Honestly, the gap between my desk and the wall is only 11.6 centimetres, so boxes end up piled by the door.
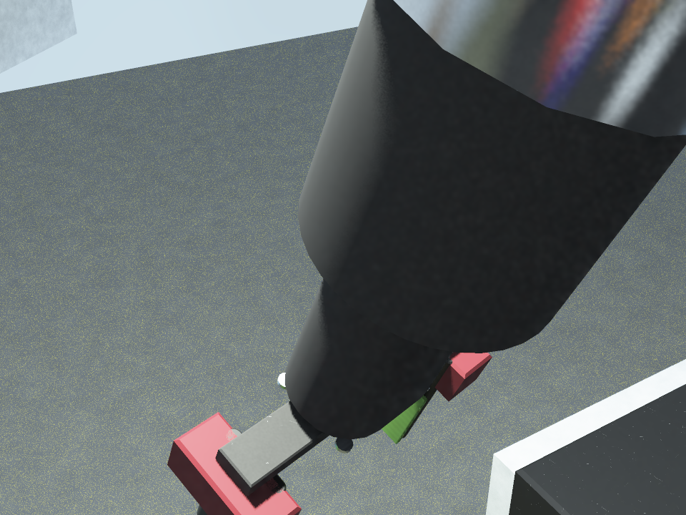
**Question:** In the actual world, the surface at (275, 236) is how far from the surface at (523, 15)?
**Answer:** approx 255.1 centimetres

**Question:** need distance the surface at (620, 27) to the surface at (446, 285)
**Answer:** I'd say 6.3 centimetres.

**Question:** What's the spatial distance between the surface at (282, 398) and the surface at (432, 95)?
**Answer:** It's about 191.1 centimetres.

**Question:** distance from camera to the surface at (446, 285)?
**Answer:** Its depth is about 16 centimetres.

